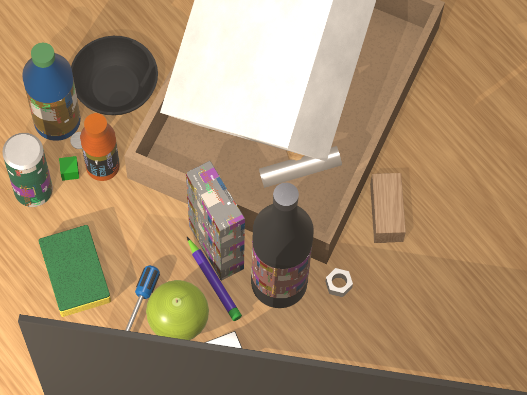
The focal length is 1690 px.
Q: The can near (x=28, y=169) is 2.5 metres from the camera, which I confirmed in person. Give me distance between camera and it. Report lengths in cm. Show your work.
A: Depth = 250.0 cm (your figure)
No estimate is needed, so the answer is 250.0 cm.
